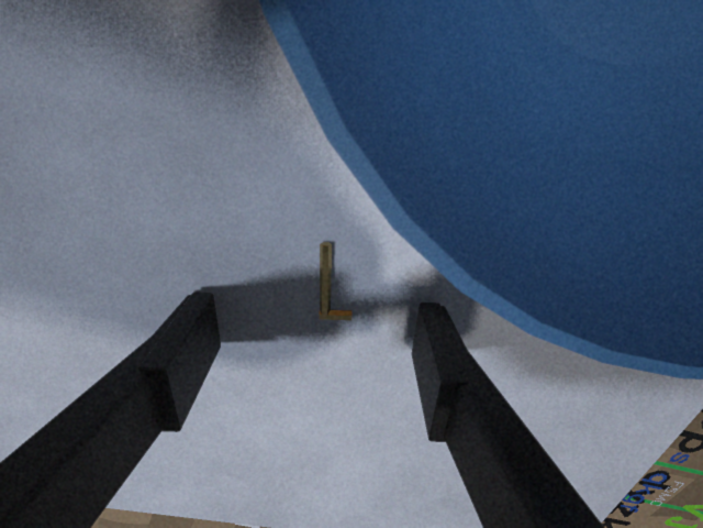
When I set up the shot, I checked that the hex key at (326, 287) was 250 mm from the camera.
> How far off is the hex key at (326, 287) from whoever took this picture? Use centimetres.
Based on your figure, 25 centimeters.
